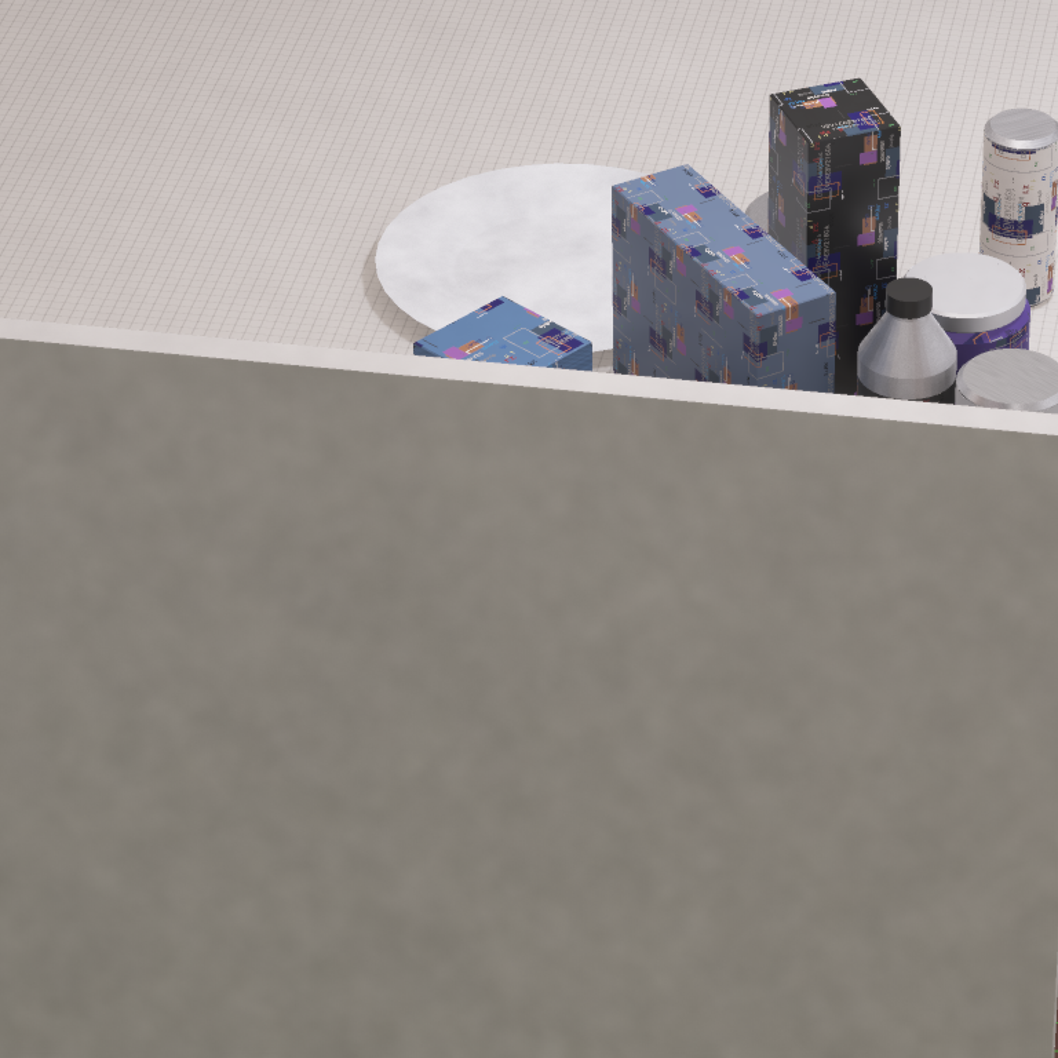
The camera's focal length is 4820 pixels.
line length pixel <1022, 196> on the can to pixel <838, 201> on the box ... 19 centimetres
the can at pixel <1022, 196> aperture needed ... 5 centimetres
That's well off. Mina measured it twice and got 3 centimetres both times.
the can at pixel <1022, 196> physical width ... 3 centimetres
